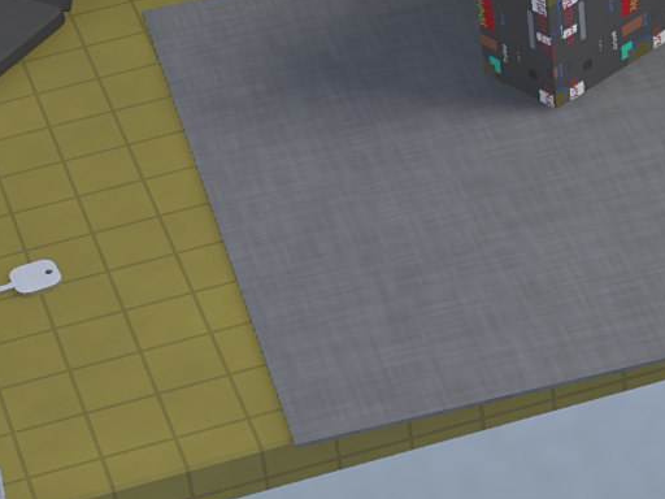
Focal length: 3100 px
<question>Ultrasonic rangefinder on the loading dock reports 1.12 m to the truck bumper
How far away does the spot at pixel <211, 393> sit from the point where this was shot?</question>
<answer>1.5 m</answer>
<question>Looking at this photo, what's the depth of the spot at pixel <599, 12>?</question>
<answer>1.65 m</answer>
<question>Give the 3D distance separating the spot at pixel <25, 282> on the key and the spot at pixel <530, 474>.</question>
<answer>1.26 m</answer>
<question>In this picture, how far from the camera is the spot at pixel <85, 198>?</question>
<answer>1.64 m</answer>
